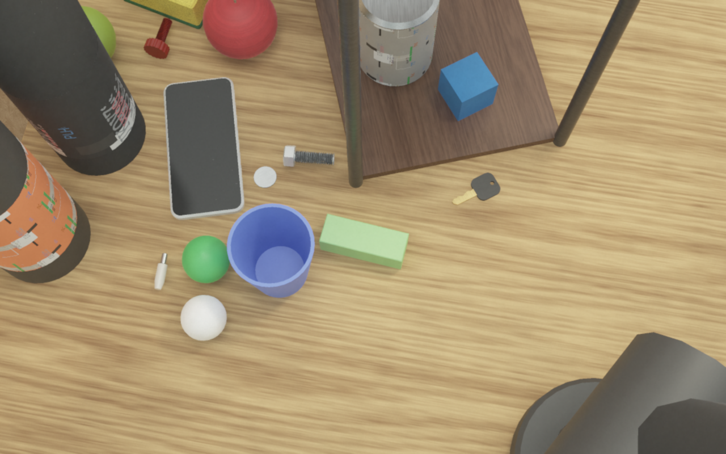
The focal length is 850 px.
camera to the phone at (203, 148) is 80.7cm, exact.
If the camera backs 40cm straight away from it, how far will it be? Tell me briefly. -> Going by the figure you gave, it's 120.7cm.
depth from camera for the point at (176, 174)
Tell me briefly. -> That's 79.9cm.
